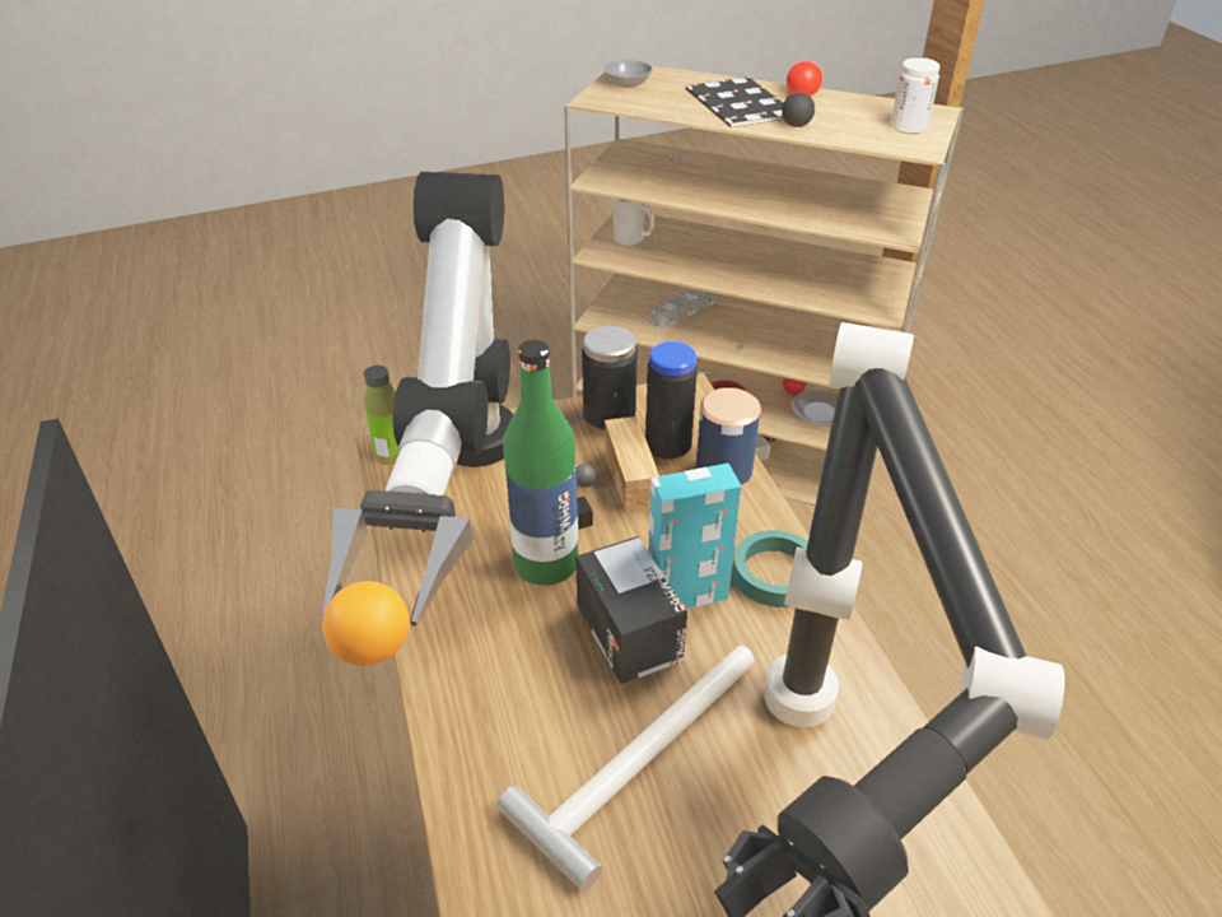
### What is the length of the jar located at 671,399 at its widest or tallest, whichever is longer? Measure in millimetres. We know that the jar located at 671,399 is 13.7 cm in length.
137 mm

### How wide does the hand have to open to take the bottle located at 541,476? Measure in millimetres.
65 mm

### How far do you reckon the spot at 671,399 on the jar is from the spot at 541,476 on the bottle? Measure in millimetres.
240 mm

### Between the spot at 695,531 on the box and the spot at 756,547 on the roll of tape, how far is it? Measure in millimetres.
142 mm

